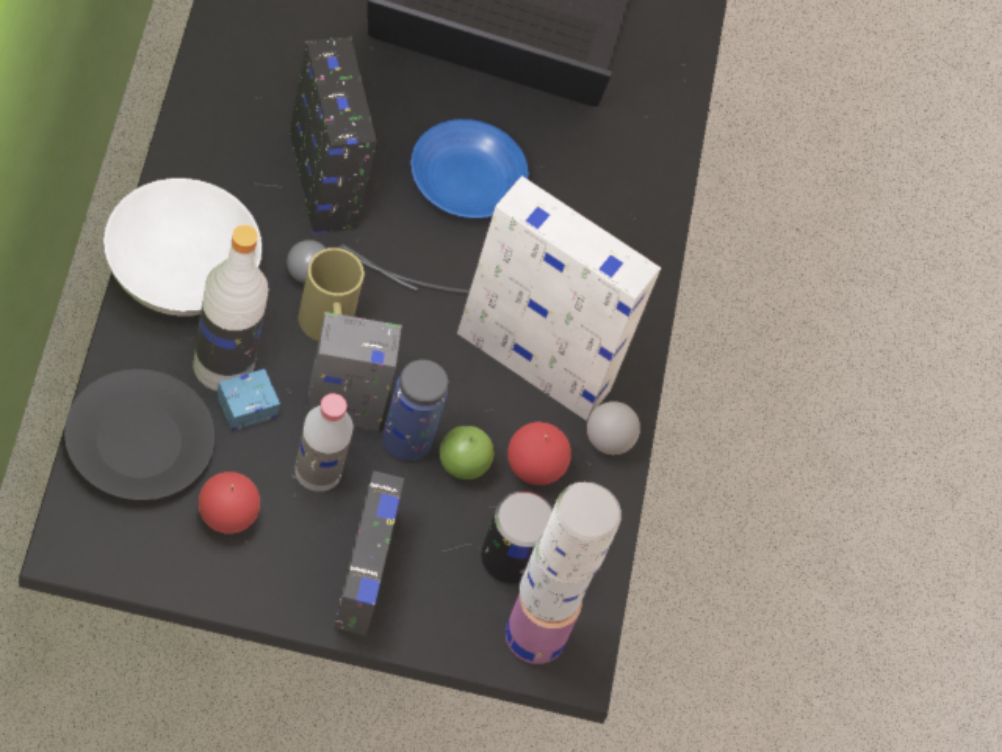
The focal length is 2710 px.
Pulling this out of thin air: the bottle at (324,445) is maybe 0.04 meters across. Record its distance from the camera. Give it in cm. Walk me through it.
Real size: about 5.4 cm
Edge pixels: (303, 437), (347, 448)
Apparent size = sqrt((347 - 303)^2 + (448 - 437)^2) = 45 px
Distance = focal length * real size / apparent size = 2710 * 5.4 / 45 = 325.2 cm
